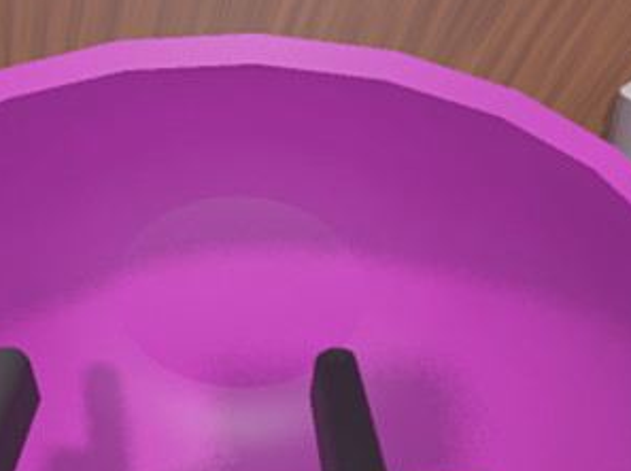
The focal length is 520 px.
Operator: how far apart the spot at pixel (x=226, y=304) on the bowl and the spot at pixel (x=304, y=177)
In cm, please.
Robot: 4.4 cm.
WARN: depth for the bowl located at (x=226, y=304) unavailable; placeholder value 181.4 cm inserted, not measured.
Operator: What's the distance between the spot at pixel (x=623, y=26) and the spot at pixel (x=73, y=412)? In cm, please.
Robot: 16.1 cm.
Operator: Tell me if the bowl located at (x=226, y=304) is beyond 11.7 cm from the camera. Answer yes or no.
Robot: Yes.
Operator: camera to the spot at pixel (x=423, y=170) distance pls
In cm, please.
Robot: 10.3 cm.
